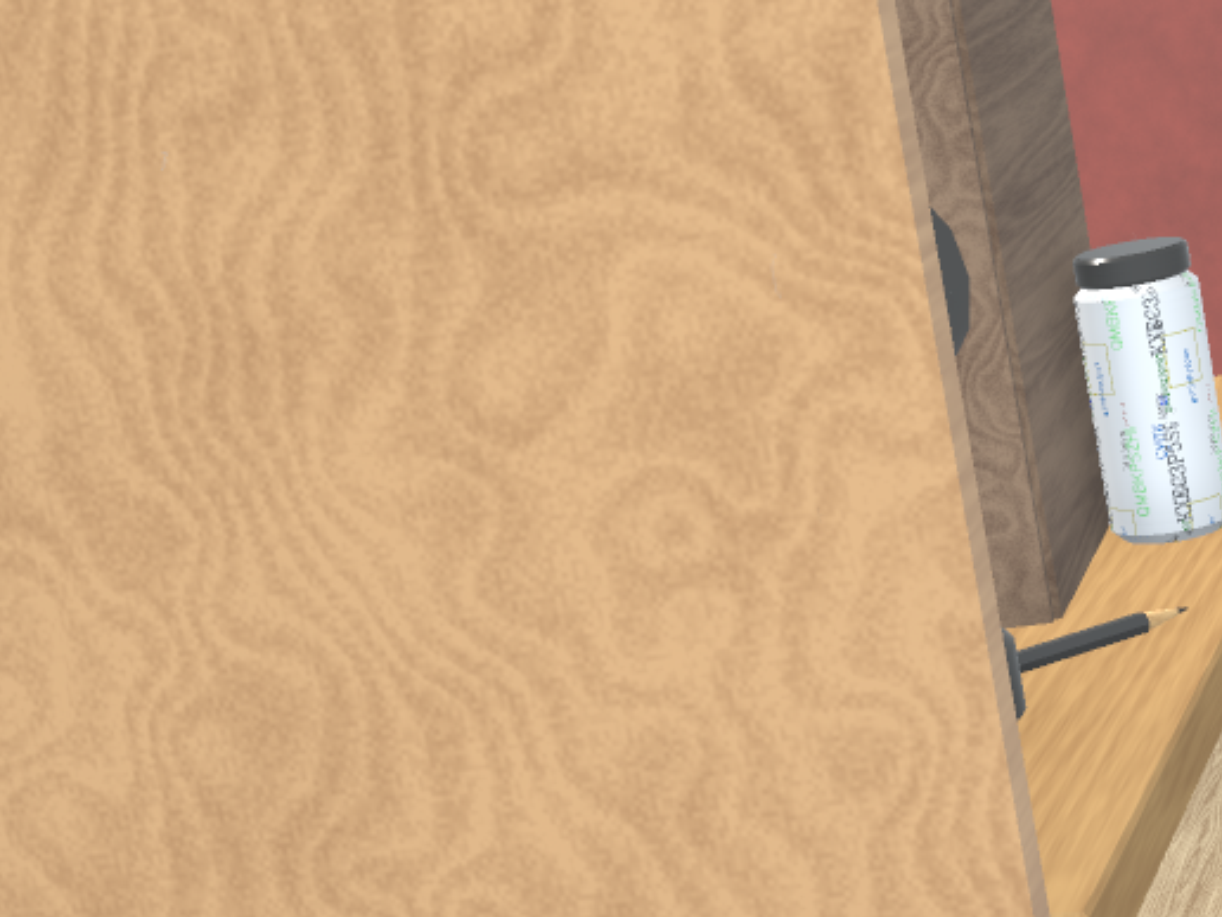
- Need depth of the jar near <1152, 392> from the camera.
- 151 cm
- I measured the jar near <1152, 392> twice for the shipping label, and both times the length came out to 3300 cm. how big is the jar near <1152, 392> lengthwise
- 3300 cm can't be right. It looks like about 15 cm.
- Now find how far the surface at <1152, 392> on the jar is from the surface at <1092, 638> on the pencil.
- 20 cm
